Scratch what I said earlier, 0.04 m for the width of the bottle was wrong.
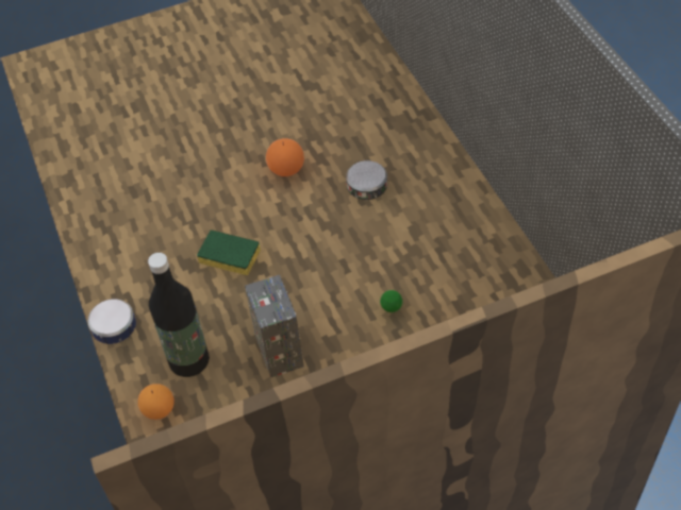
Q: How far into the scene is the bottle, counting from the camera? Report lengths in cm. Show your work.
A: Physical size ~ 7.3 cm
Endpoints: (153, 320), (195, 308)
Size in the image = sqrt((195 - 153)**2 + (320 - 308)**2) = 44 px
Focal length ~ 1020 px
Distance = focal length * physical size / size in the image = 1020 * 7.3 / 44 = 169.2 cm
